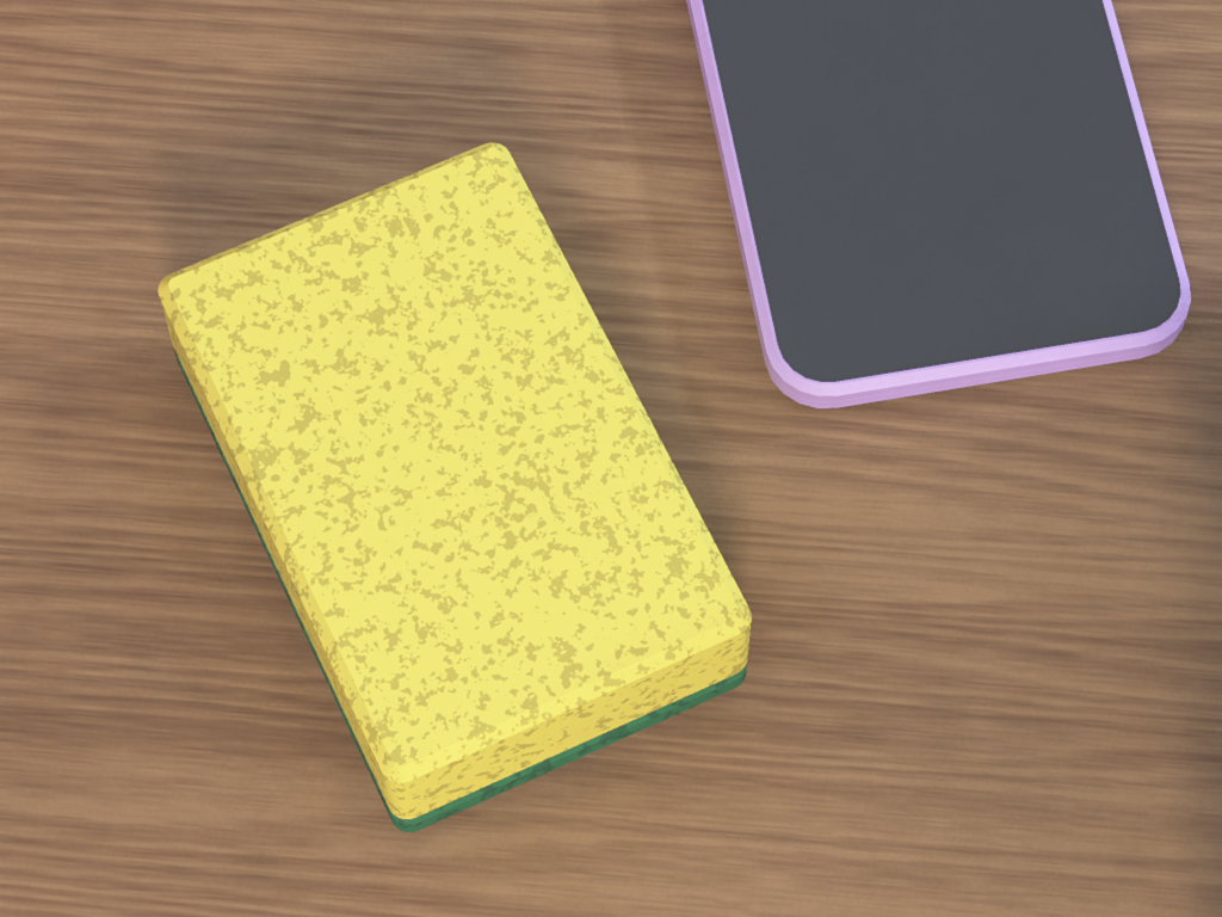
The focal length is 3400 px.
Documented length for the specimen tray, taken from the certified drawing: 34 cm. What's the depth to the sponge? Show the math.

Actual size: about 10.3 cm
Opposite edges: (333, 206), (588, 754)
Apparent size = sqrt((588 - 333)^2 + (754 - 206)^2) = 604 px
Depth = focal length * actual size / apparent size = 3400 * 10.3 / 604 = 58.0 cm
